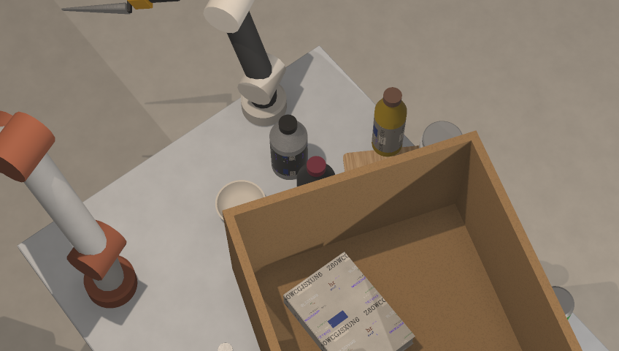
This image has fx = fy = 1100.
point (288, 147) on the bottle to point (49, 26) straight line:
4.9 ft.
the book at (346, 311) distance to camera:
5.6 ft.
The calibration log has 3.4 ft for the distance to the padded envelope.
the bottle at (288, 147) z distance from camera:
5.8 ft.
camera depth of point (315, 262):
5.9 ft.
